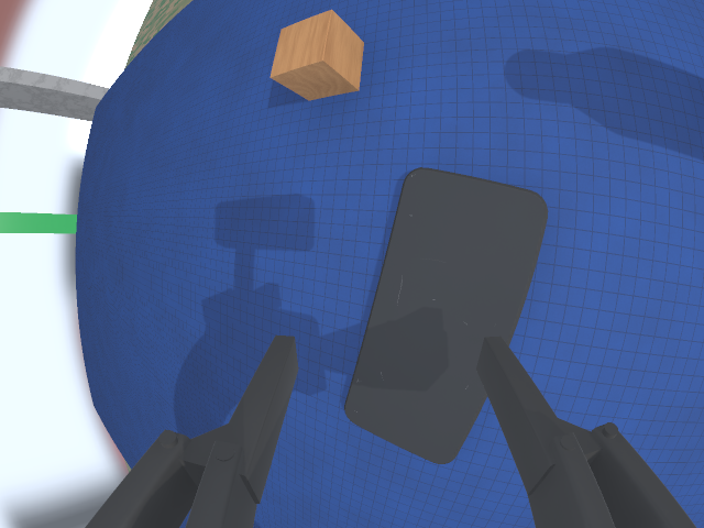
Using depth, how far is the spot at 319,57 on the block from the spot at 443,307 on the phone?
144mm
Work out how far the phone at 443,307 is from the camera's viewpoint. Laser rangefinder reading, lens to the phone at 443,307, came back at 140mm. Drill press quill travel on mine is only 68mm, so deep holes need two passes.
140mm
